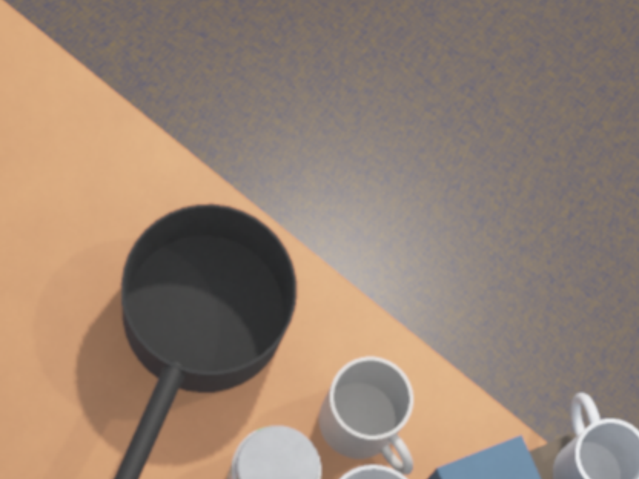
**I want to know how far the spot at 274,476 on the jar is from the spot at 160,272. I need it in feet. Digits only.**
0.9

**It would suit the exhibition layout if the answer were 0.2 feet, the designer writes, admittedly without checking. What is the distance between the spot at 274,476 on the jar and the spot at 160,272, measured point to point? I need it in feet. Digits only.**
0.9

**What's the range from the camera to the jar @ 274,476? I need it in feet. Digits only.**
6.4

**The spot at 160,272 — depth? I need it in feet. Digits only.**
6.9

